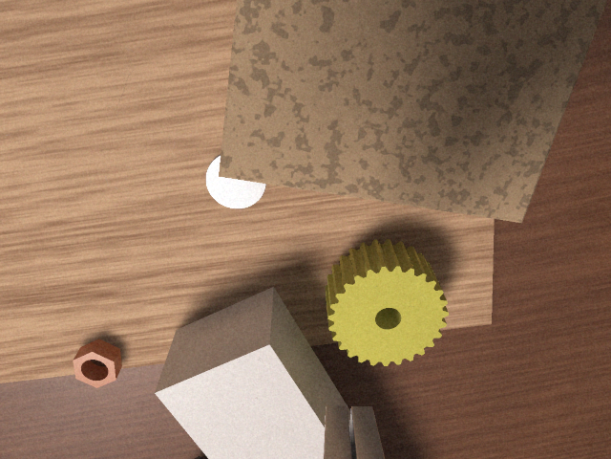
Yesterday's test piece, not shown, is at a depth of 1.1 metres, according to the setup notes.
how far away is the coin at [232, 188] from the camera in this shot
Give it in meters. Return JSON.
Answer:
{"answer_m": 0.183}
